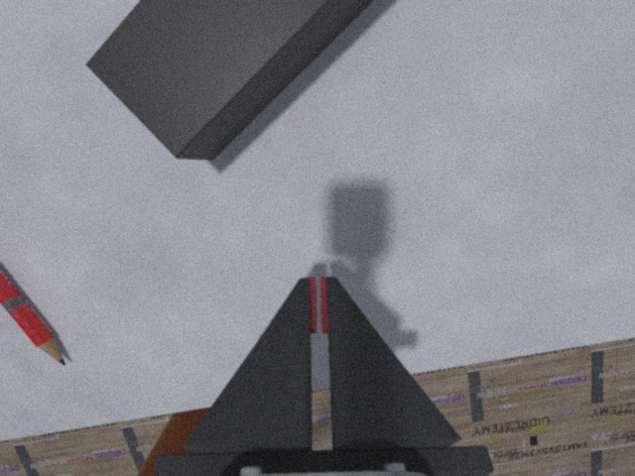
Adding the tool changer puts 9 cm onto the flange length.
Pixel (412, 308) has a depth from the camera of 18.8 cm.
